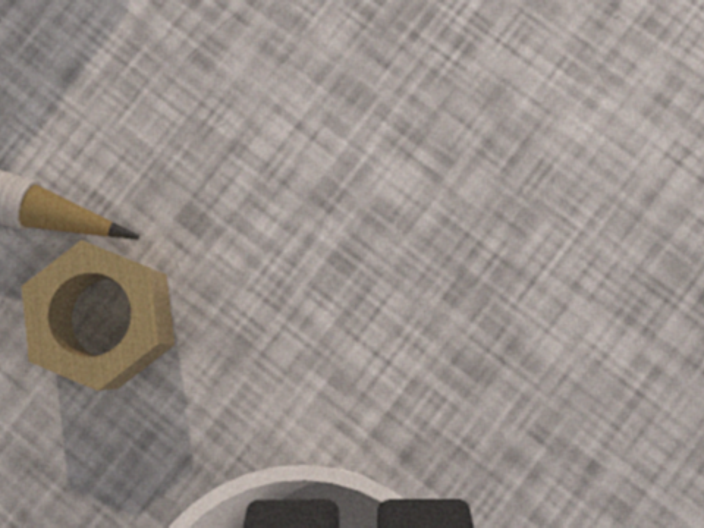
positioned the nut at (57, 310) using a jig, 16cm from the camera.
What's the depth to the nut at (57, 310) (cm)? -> 16cm.
